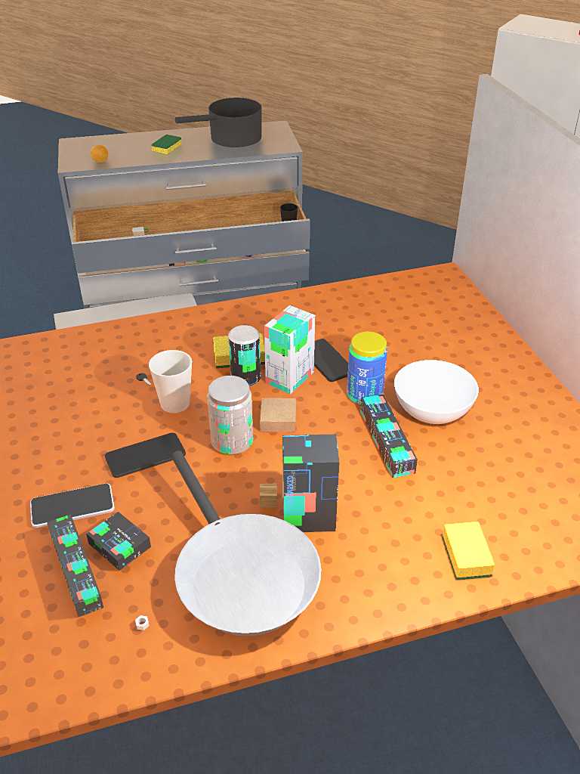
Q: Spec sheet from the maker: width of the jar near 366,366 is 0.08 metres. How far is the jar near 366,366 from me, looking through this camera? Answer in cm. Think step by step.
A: Physical size ≈ 8.0 cm (as stated)
Opposite edges: (348, 367), (385, 369)
Size in the image = √((385 - 348)² + (369 - 367)²) = 37 px
Focal length ≈ 820 px
Distance = focal length × physical size / size in the image = 820 × 8.0 / 37 = 177.3 cm
